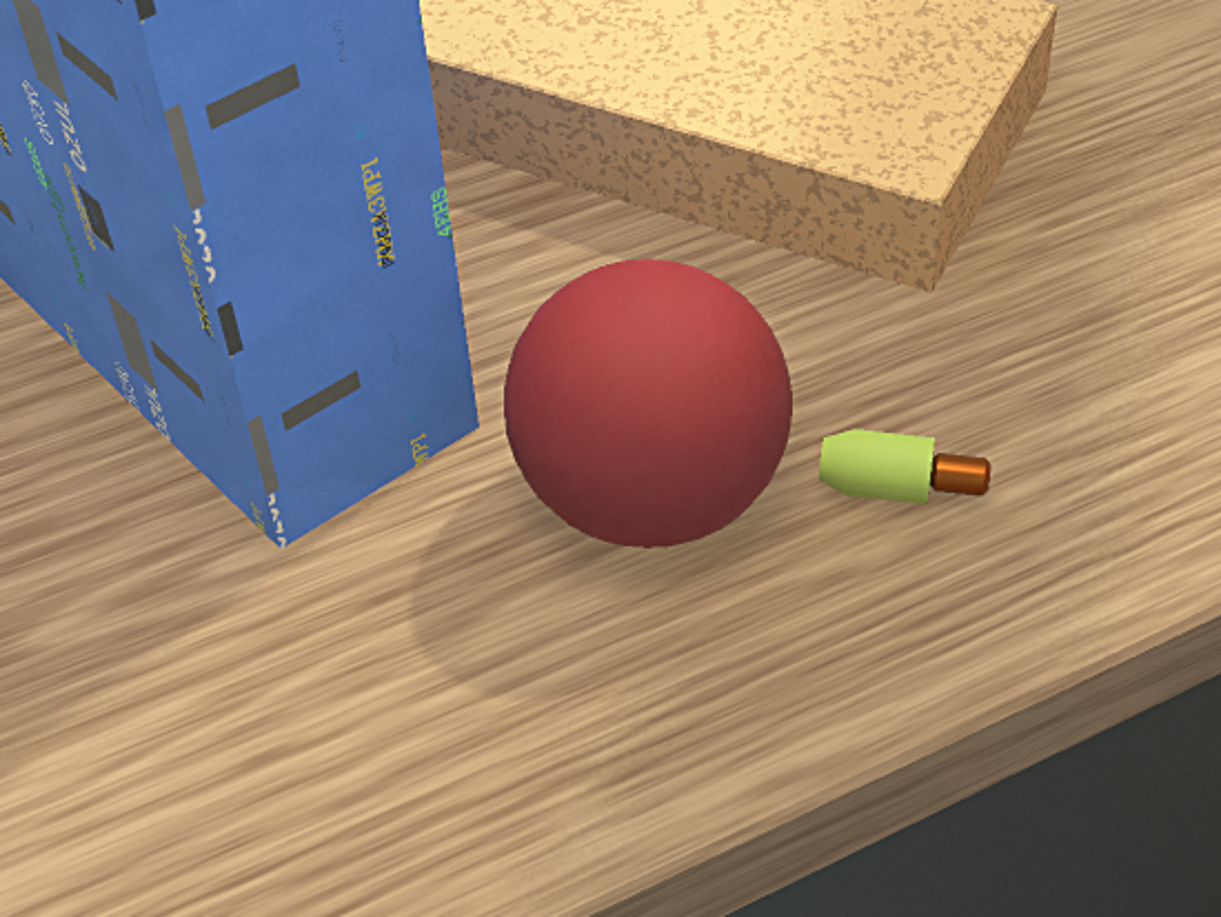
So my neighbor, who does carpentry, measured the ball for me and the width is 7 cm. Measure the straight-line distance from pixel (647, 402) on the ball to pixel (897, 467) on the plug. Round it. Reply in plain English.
8 cm

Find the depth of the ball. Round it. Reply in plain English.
That's 47 cm.

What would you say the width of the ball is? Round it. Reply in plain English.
No need to estimate: it's 7 cm.

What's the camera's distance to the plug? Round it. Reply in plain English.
It's 52 cm away.

